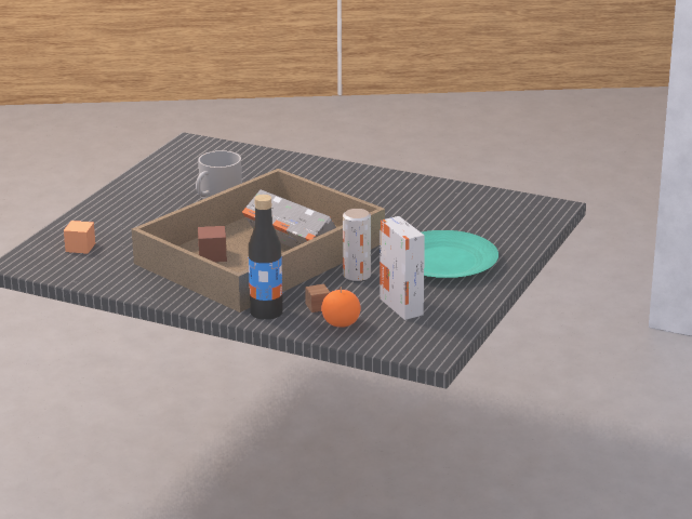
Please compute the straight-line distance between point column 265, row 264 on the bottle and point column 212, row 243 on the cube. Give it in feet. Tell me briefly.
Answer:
It's about 0.9 ft.
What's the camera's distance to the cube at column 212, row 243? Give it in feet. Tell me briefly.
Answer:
10.6 ft.
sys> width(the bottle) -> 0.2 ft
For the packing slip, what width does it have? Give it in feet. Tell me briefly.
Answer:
0.2 ft
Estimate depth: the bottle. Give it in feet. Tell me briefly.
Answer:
That's 10.6 ft.
